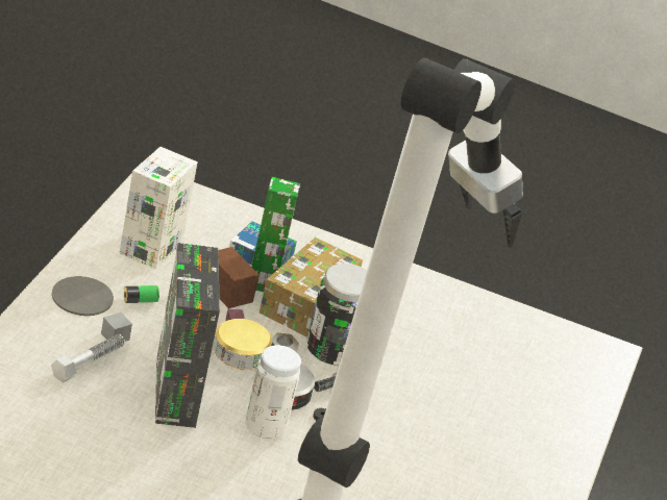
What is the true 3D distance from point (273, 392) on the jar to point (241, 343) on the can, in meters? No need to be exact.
0.2 m
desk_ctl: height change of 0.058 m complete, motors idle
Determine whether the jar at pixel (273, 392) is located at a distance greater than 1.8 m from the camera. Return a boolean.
true
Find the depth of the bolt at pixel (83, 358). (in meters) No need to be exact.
2.6 m
